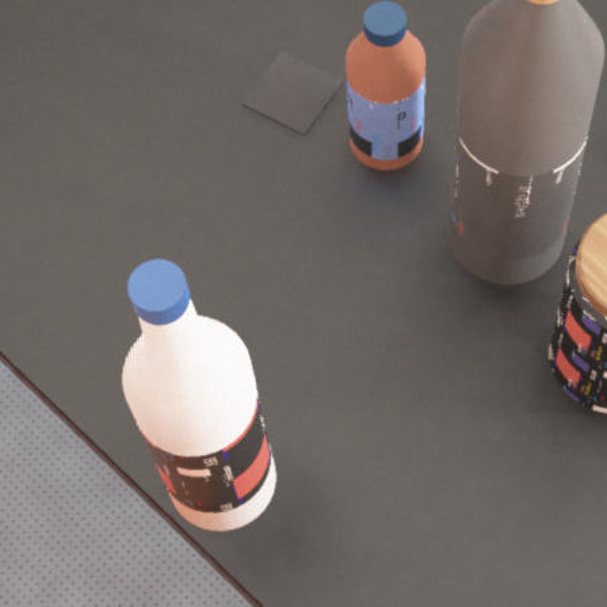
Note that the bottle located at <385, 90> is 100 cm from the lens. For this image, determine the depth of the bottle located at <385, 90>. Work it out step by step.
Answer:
Depth ≈ 100.0 cm (from the question)
No estimate is needed, so the answer is 100.0 cm.
